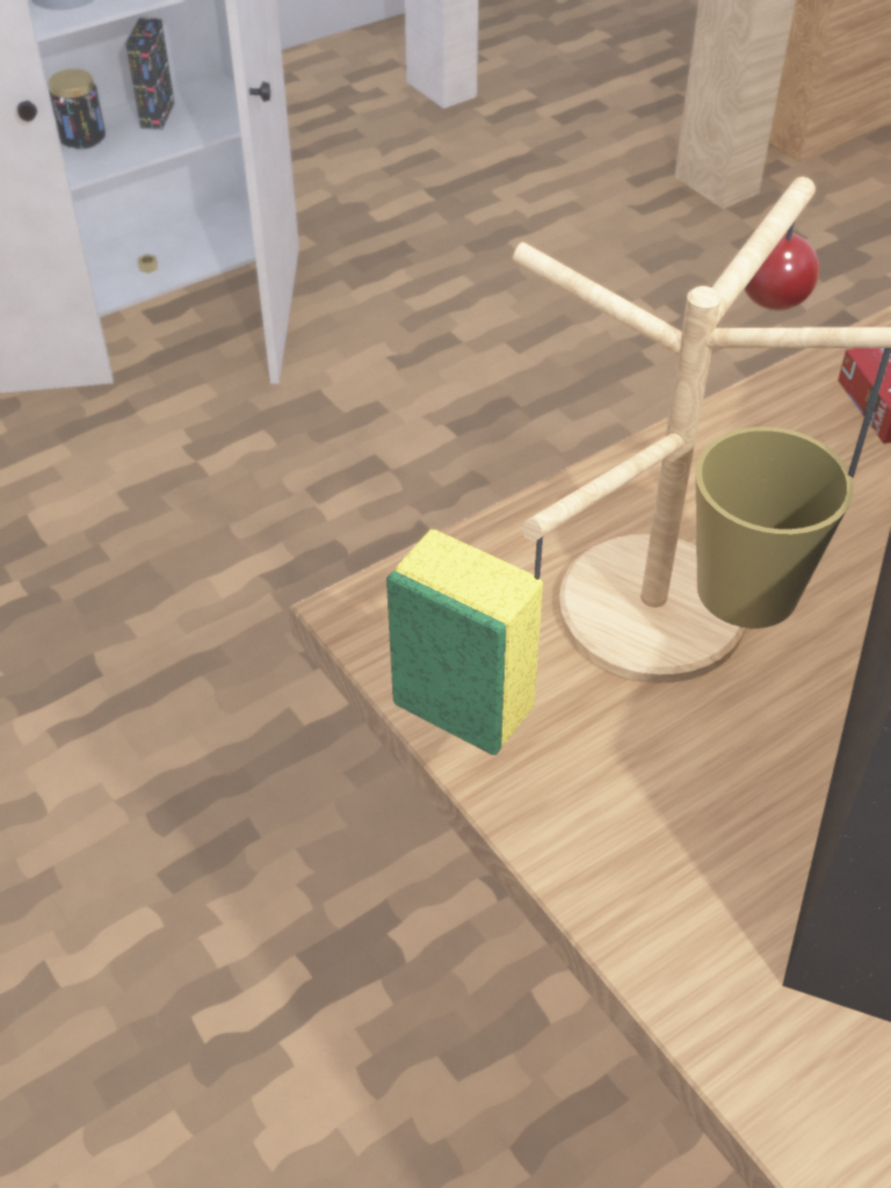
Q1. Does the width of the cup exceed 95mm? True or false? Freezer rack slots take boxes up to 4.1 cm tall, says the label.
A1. False.

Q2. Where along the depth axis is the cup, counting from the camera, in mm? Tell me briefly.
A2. Roughly 730mm from the viewpoint.

